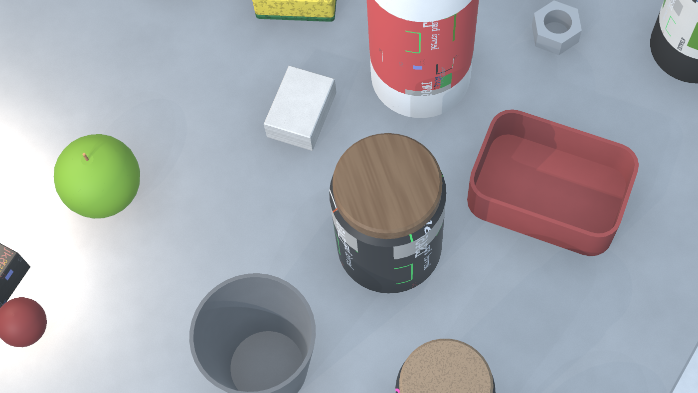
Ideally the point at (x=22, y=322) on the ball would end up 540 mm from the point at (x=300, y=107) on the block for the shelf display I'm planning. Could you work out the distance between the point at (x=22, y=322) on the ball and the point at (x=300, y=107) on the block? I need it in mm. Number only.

287

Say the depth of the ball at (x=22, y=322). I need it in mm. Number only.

883

